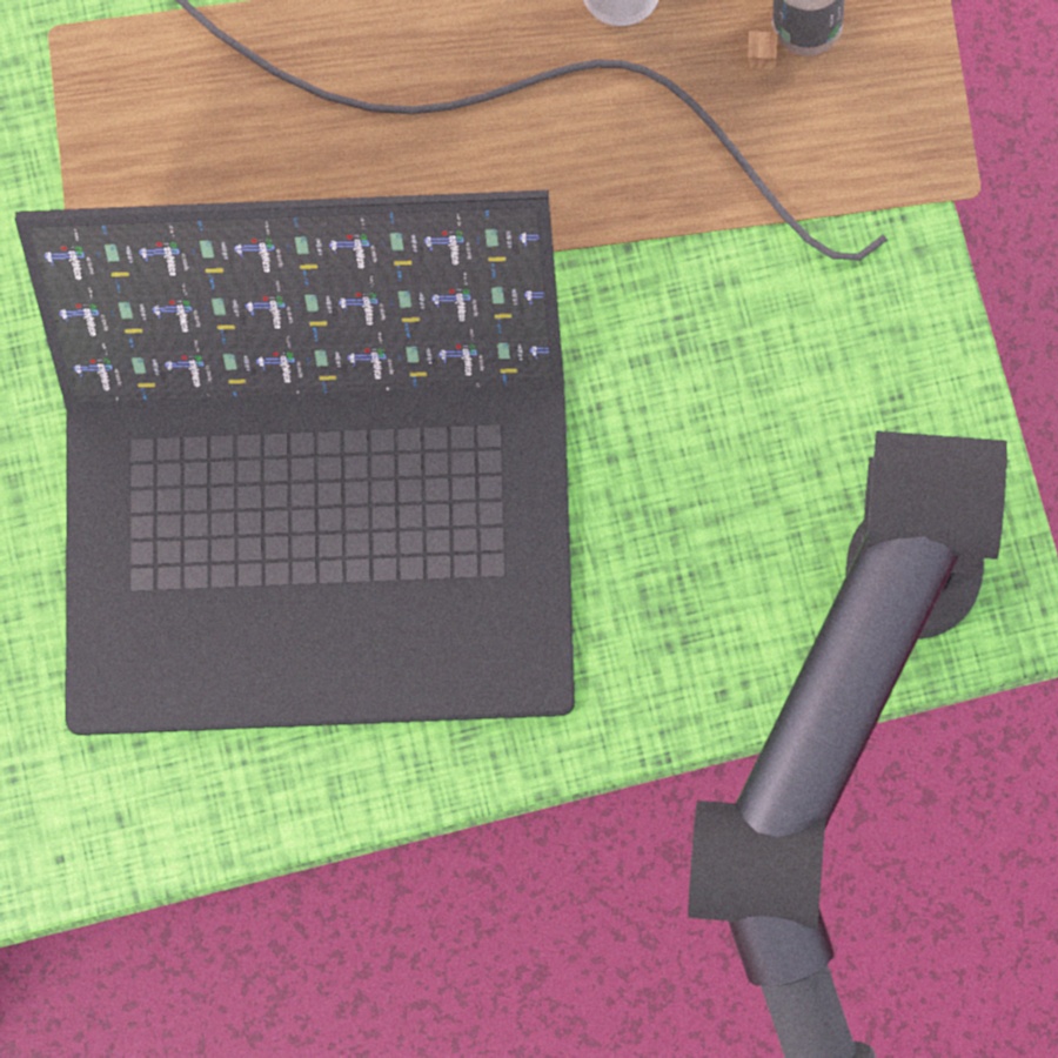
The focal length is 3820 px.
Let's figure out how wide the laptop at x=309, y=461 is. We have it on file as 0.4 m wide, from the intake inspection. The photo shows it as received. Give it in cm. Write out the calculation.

True span ≈ 40.0 cm (as stated)
There's nothing to calculate: the width is 40.0 cm.
